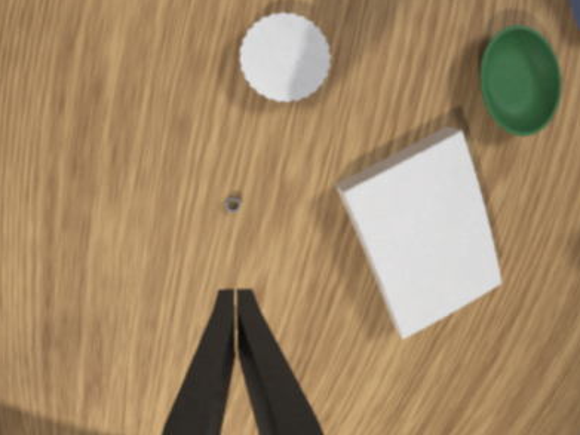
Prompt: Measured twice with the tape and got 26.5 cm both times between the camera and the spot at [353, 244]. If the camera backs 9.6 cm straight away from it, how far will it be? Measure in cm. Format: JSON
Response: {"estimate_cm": 36.1}

